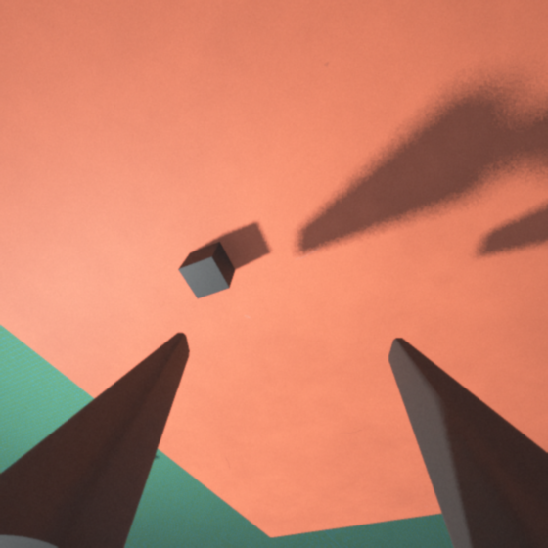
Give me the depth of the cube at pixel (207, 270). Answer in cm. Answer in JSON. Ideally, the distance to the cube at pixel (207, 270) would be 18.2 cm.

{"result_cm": 13.7}

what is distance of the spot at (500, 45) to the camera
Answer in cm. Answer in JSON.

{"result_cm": 10.4}

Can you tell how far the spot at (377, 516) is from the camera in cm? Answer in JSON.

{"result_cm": 31.9}

